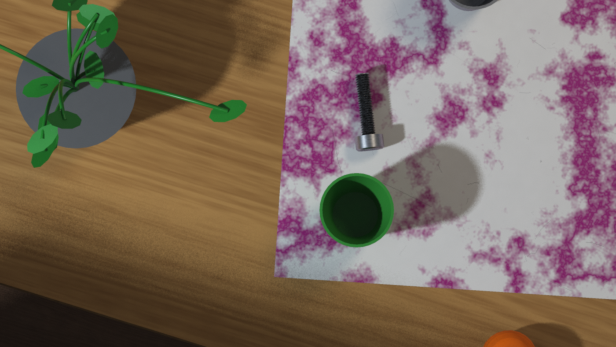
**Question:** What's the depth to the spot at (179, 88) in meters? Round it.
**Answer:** 2.9 m

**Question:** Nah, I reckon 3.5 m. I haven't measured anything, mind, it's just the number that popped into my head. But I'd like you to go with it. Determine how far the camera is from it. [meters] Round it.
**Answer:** 2.9 m

